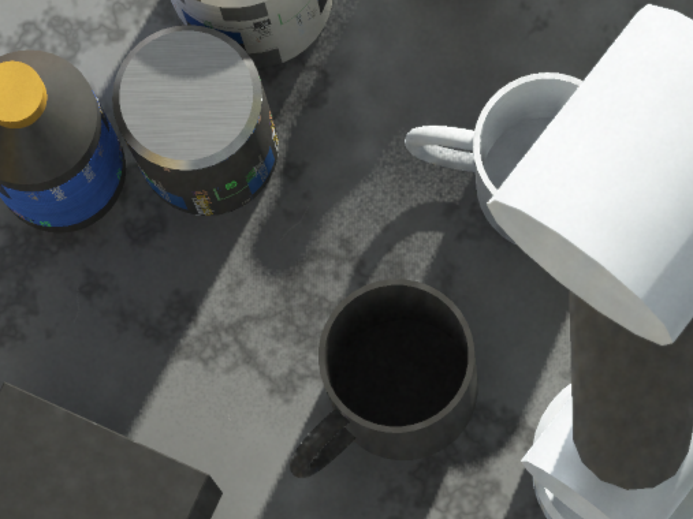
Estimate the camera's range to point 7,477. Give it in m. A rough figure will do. It's roughly 1.5 m from the lens.
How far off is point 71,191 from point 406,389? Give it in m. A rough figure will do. Approximately 0.2 m.
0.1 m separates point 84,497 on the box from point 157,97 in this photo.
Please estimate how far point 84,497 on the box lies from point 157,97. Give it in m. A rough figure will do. 0.1 m
